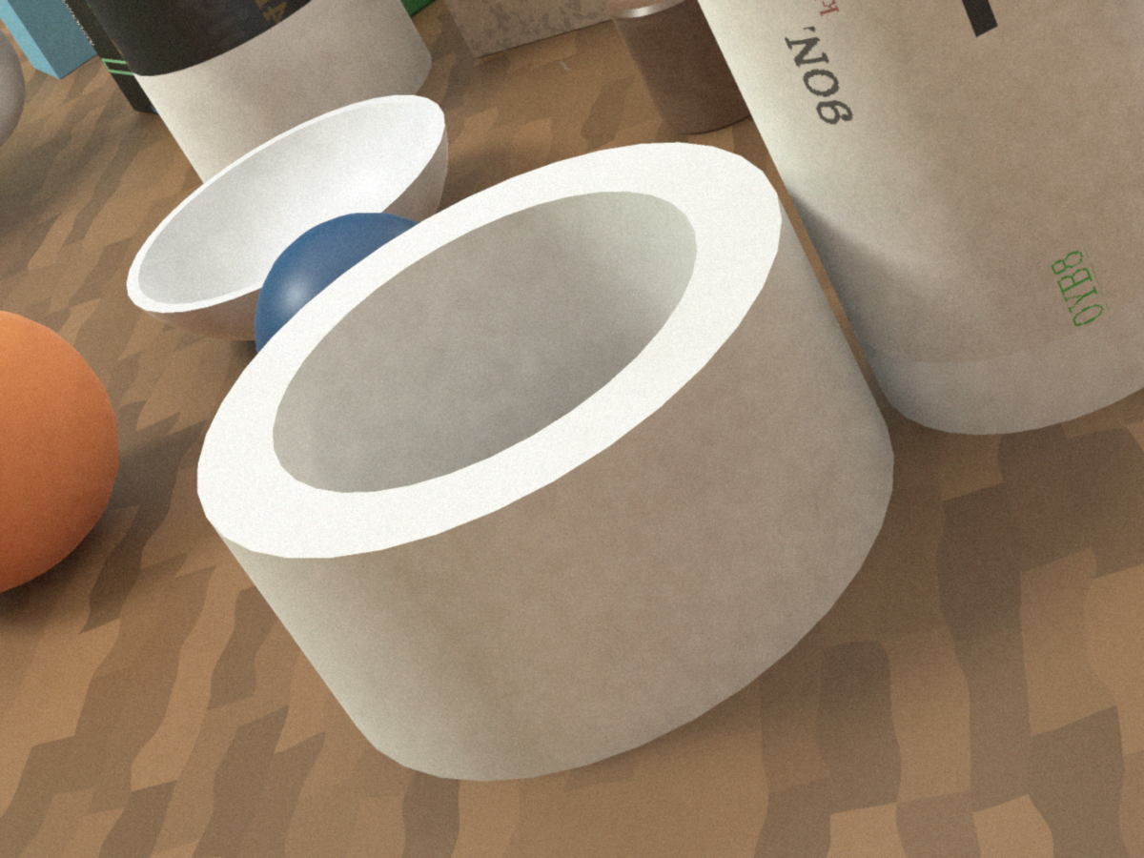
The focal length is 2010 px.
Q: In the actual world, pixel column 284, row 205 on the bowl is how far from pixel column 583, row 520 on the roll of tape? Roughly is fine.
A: Approximately 25 cm.
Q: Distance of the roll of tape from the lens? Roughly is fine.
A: Approximately 28 cm.
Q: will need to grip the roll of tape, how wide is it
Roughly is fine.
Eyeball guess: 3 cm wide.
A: Approximately 10 cm.
